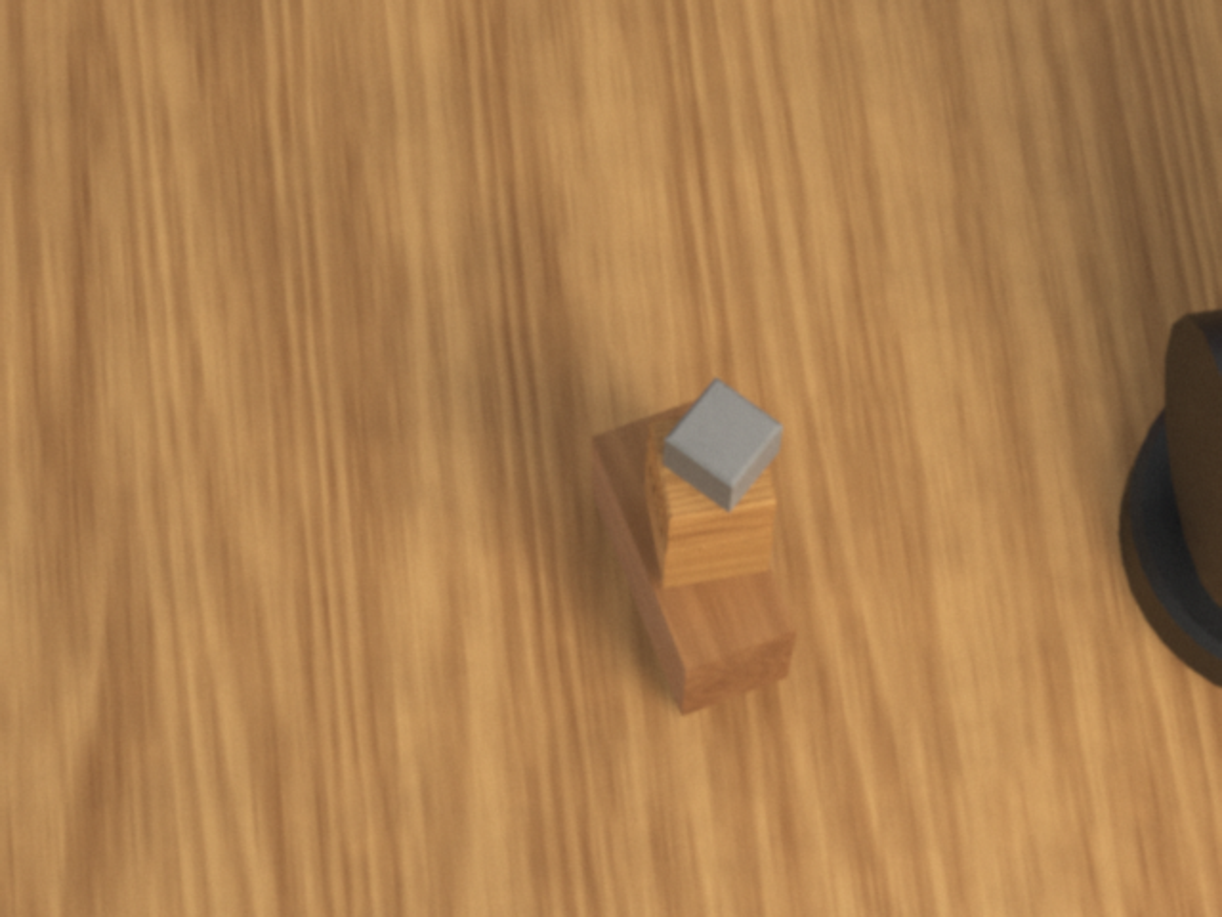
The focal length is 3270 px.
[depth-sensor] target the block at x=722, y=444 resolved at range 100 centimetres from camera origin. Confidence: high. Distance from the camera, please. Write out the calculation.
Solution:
Depth = 100.0 cm (your figure)
No estimate is needed, so the answer is 100.0 cm.
